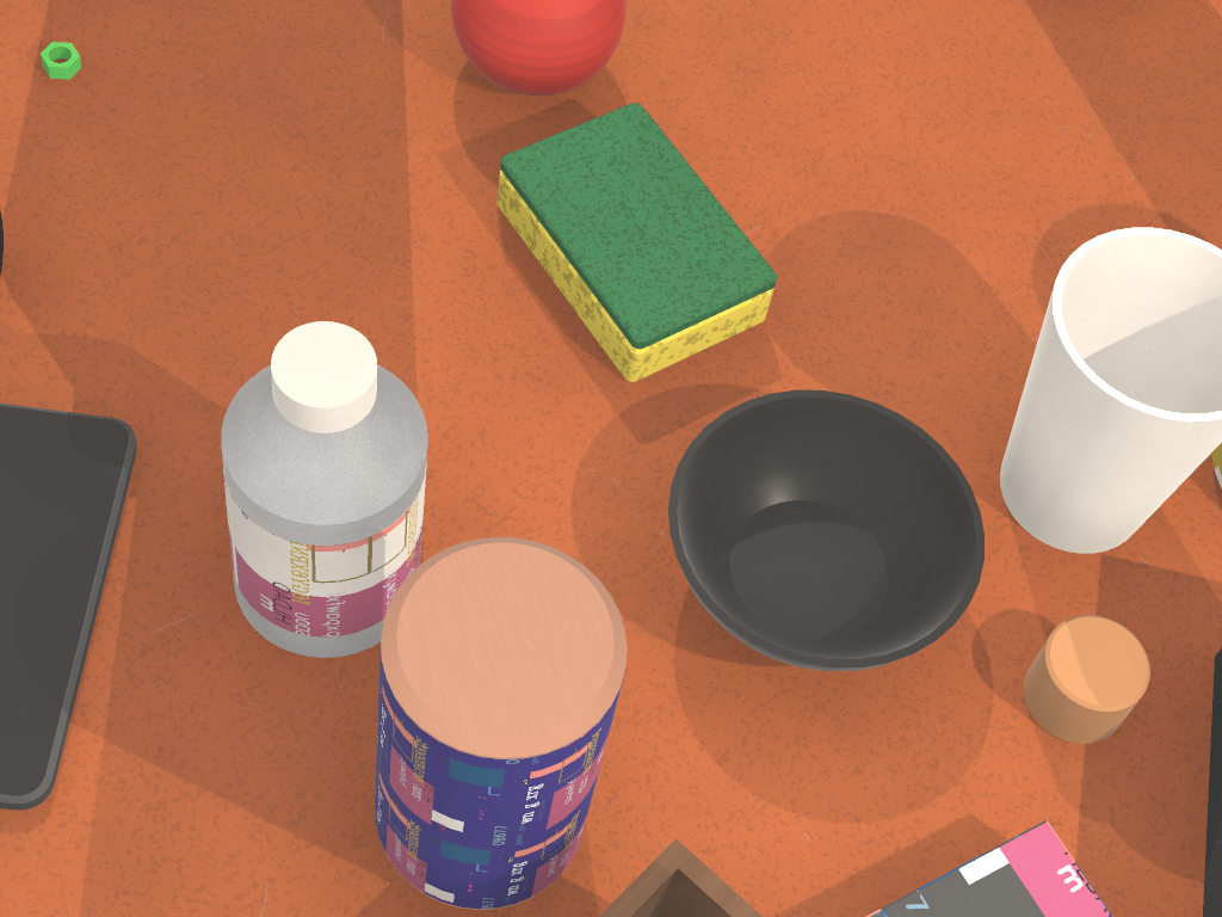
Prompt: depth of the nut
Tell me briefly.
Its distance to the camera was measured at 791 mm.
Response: The answer is 791 mm.

